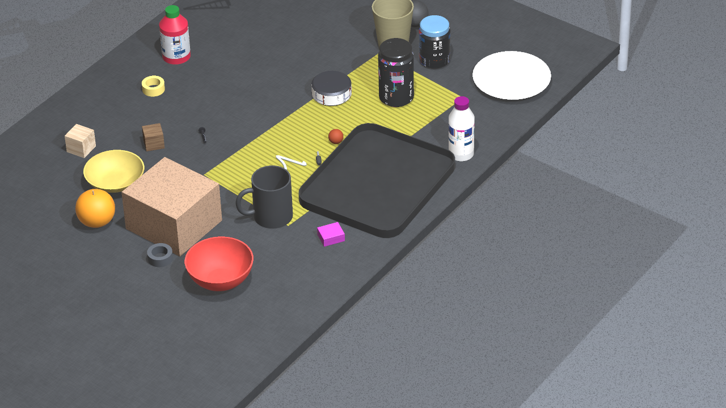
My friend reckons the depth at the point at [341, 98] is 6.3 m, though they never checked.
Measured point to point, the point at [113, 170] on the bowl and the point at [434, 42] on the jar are 0.7 m apart.
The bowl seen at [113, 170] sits 4.8 m from the camera.
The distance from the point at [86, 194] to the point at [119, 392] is 0.5 m.
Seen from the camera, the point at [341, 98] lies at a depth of 4.9 m.
